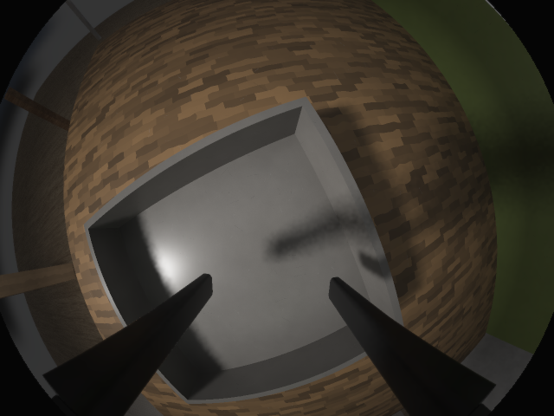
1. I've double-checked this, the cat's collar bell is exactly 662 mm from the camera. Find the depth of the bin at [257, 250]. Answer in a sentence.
I'd estimate 166 mm.
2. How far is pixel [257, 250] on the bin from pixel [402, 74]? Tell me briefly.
About 339 mm apart.
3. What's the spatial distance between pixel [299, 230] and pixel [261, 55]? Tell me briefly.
Looks like 226 mm.
